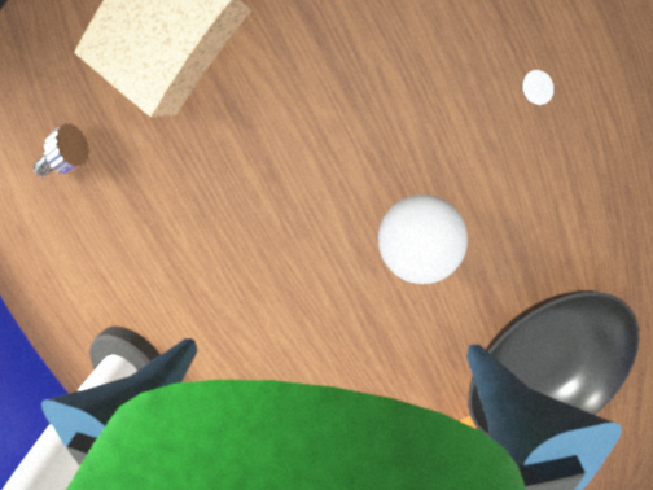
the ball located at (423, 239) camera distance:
19.9 centimetres
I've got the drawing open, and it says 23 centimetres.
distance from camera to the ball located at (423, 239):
23 centimetres
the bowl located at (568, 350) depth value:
31.6 centimetres
